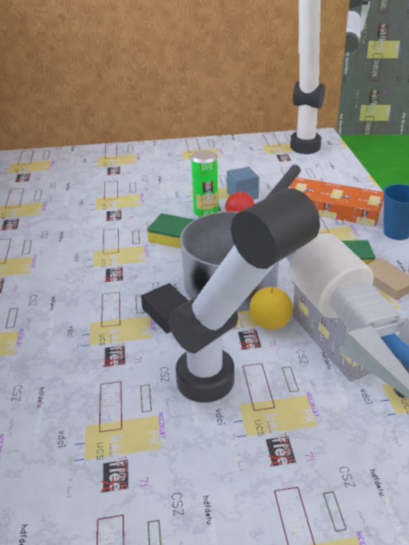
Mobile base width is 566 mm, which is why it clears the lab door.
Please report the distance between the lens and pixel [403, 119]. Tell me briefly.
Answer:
Along the camera's viewing axis, pixel [403, 119] is 3651 mm out.
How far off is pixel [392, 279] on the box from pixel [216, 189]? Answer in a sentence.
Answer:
Taking depth into account, pixel [392, 279] on the box and pixel [216, 189] are 397 mm apart.
